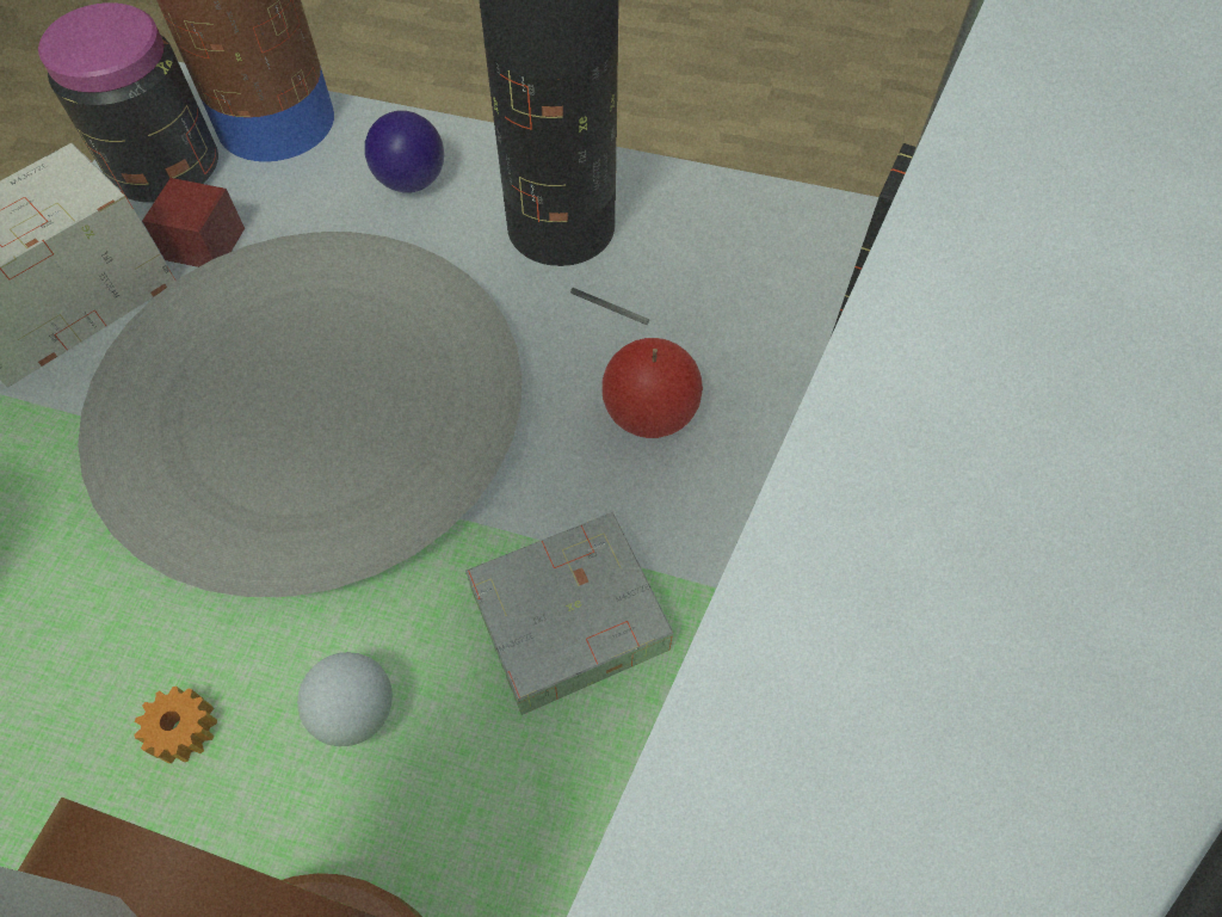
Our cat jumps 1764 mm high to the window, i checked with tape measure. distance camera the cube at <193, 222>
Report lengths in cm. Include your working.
Actual span ≈ 5.7 cm
Edge pixels: (151, 238), (231, 200)
Apparent span = √((231 − 151)² + (238 − 200)²) = 89 px
Focal length ≈ 940 px
Depth = focal length × actual span / apparent span = 940 × 5.7 / 89 = 60.2 cm
